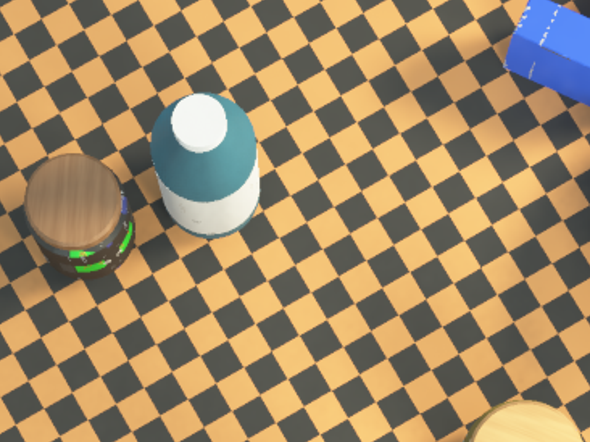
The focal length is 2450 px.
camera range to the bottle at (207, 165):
138 cm
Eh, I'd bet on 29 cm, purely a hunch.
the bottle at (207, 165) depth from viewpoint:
138 cm
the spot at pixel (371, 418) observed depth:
151 cm
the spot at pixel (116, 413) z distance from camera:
151 cm
